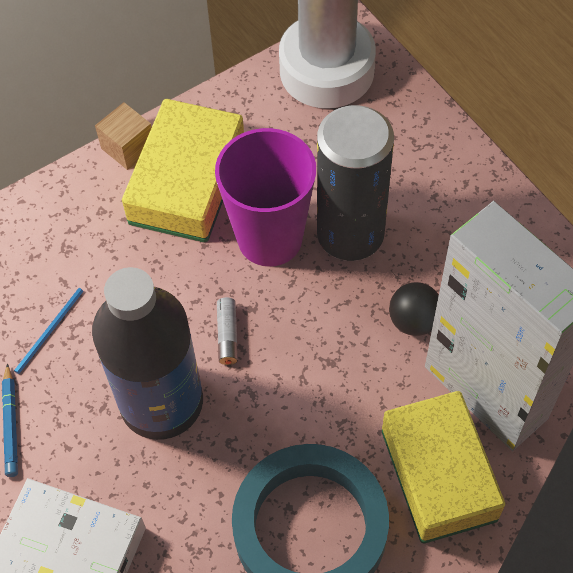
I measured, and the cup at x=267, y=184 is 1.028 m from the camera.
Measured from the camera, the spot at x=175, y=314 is 0.846 m away.
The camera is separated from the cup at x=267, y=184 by 1.028 m.
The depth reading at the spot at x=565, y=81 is 2.333 m.
